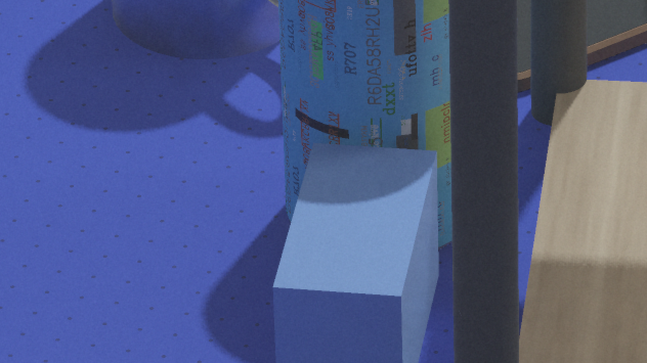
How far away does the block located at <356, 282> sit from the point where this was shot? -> 5.2 feet.
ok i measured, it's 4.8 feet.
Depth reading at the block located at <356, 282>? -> 4.8 feet.
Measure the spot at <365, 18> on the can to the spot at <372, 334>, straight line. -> 0.3 feet.
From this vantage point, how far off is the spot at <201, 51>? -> 5.4 feet.
